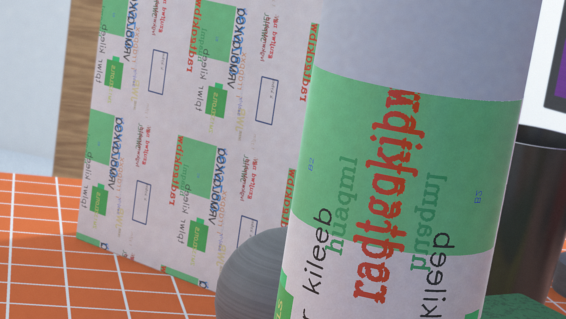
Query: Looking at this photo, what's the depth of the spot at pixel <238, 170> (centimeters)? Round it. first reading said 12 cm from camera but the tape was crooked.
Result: 58 cm
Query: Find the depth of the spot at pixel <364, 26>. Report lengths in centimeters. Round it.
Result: 37 cm
